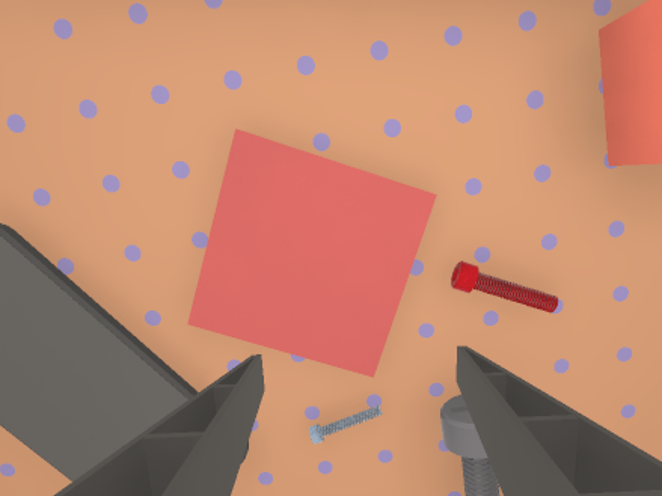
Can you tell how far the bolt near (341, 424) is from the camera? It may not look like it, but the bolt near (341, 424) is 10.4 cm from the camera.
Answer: 10.4 cm
